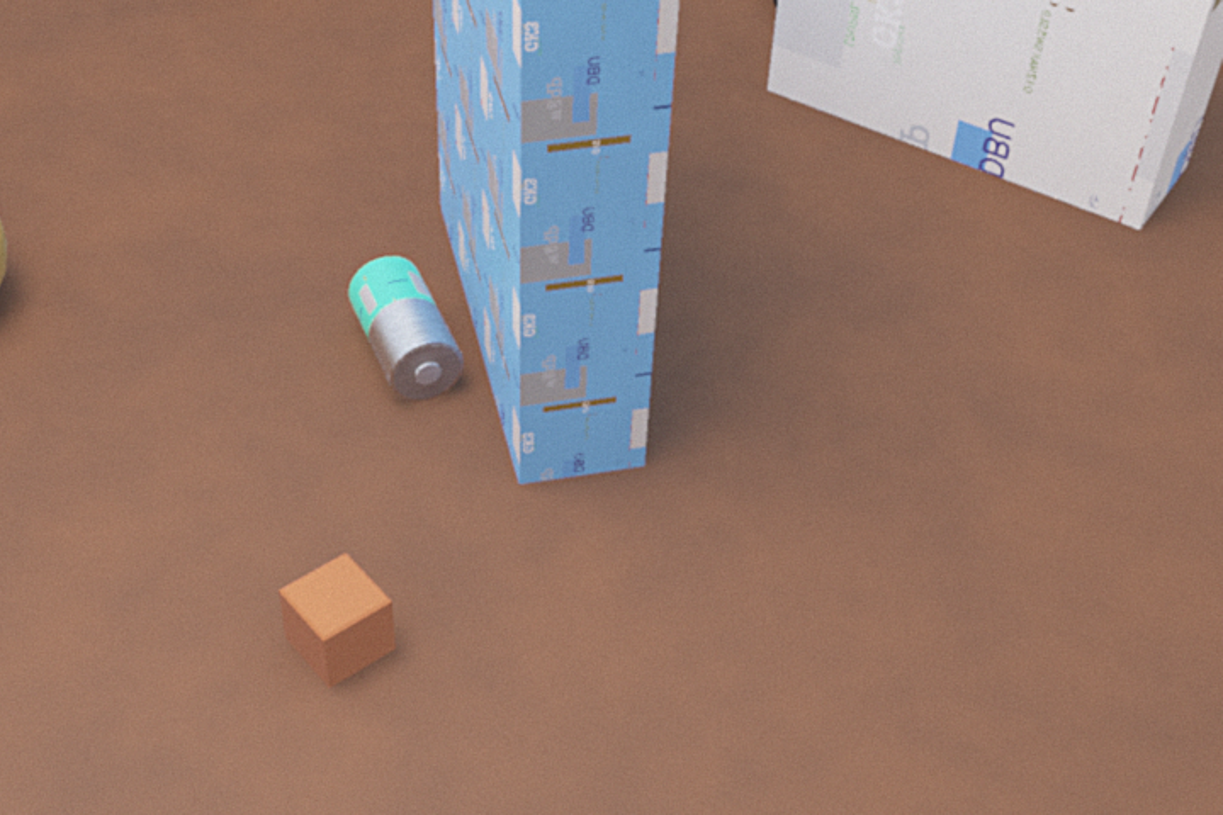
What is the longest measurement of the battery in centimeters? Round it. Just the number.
7
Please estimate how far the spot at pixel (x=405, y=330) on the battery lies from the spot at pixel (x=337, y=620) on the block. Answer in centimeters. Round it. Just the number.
16
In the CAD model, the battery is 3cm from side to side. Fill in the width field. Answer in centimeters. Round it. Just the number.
3
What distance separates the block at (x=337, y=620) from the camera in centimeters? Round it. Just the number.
58
